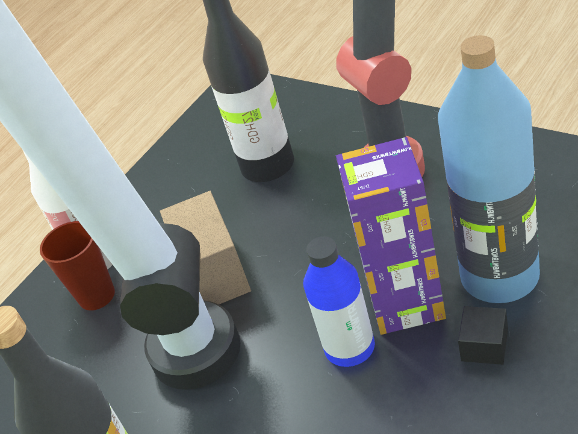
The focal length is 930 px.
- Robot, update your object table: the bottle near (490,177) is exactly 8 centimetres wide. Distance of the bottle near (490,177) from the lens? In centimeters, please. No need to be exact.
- 84 centimetres
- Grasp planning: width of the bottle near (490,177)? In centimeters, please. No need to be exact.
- 8 centimetres
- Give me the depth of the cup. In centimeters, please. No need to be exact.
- 103 centimetres
